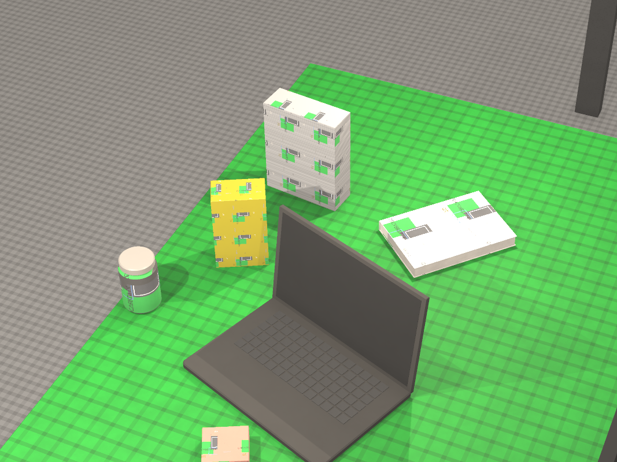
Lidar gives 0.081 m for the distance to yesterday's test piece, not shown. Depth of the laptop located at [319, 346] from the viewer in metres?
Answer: 2.2 m
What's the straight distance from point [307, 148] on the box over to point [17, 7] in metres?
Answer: 2.6 m
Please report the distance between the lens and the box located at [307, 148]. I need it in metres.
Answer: 2.4 m
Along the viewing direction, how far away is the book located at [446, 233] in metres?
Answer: 2.4 m
